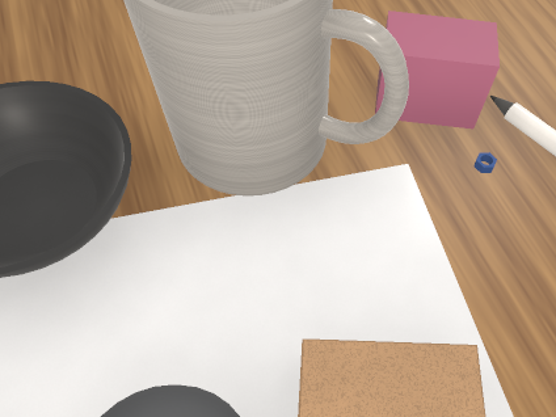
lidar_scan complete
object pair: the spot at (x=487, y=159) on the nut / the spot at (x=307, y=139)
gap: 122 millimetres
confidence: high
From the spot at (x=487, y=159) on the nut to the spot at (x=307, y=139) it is 122 millimetres.
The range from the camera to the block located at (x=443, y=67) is 296 millimetres.
